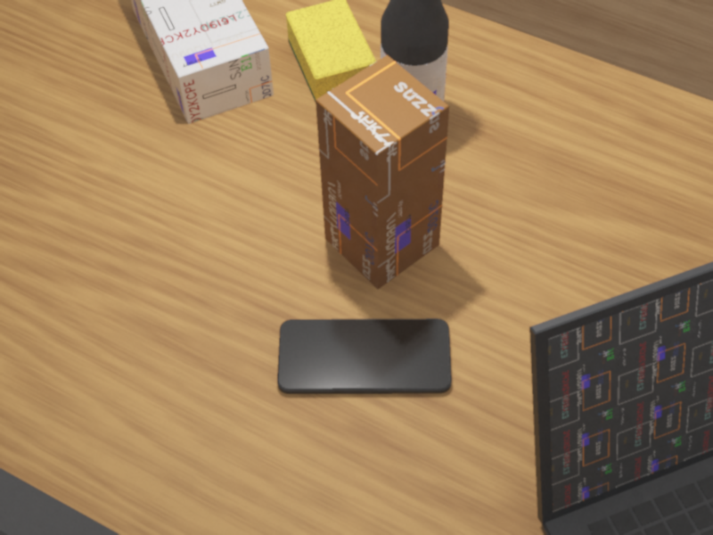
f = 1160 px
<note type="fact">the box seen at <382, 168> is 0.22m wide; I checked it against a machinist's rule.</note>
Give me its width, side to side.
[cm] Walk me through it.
Actual span = 22.0 cm (your figure)
Answer: 22.0 cm
